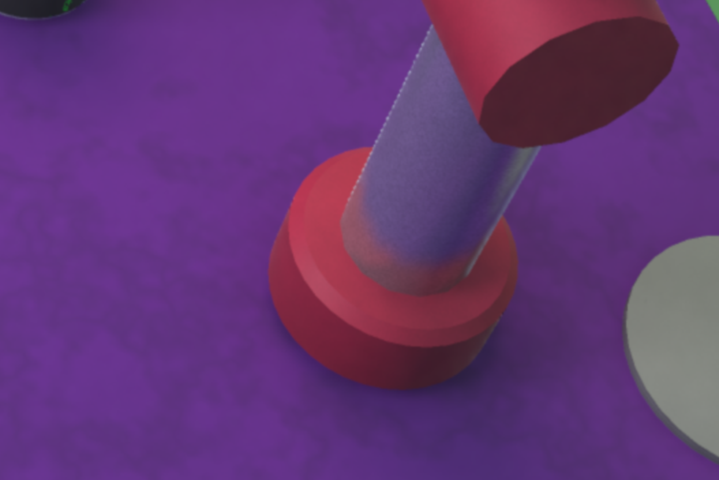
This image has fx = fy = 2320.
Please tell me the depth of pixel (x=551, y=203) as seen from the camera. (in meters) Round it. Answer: 0.82 m.
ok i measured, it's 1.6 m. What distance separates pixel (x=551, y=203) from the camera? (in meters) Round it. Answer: 1.6 m.
